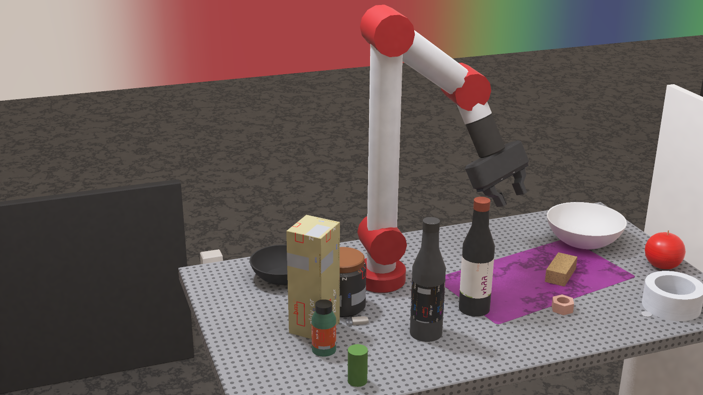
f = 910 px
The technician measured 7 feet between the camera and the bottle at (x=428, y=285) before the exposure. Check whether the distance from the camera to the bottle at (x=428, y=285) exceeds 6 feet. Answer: yes
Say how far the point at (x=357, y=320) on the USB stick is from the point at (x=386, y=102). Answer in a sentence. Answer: The vector from the point at (x=357, y=320) on the USB stick to the point at (x=386, y=102) has a length of 2 feet.
